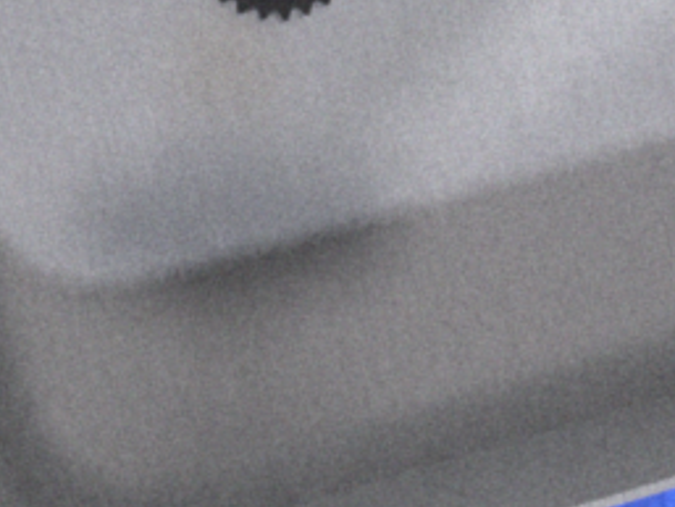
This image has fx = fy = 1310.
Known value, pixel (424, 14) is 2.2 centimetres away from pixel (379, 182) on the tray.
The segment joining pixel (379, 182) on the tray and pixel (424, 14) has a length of 2.2 centimetres.
